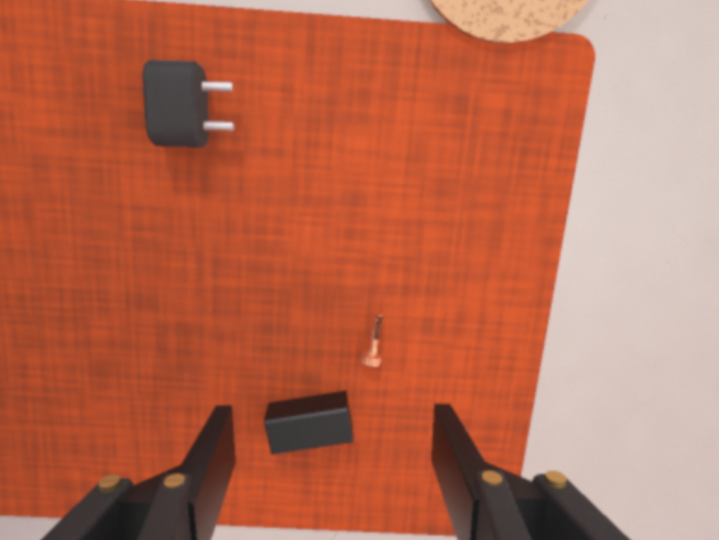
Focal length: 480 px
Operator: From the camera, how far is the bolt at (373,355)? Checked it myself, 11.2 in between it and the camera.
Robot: 11.2 in
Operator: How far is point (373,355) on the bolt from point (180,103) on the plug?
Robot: 6.7 in
